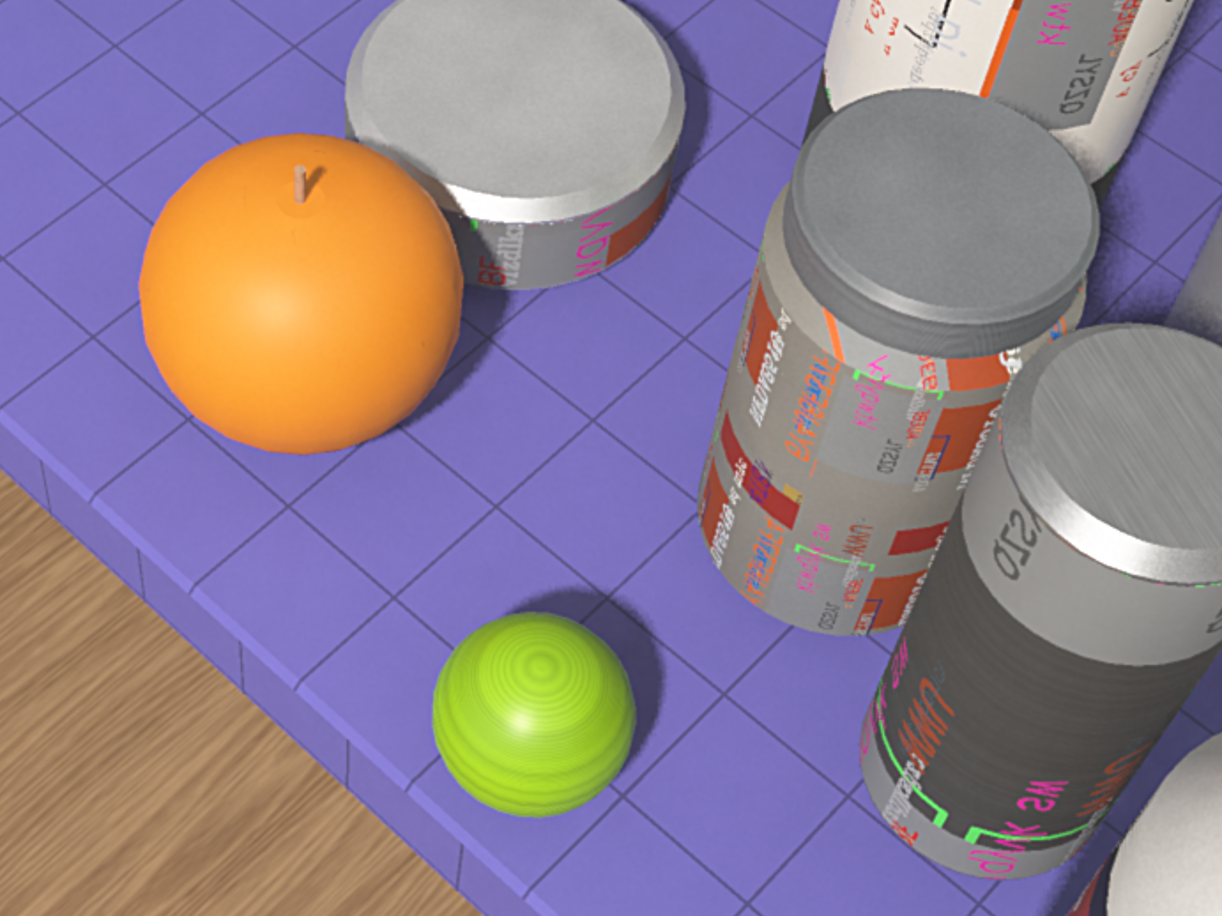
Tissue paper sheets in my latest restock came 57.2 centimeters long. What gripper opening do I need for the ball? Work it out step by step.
Distance from the camera ≈ 46.5 cm
Edge pixels: (432, 714), (633, 714)
Apparent span = 633 − 432 = 201 px
Focal length ≈ 2260 px
Actual span = distance from the camera × apparent span / focal length = 46.5 × 201 / 2260 = 4.1 cm
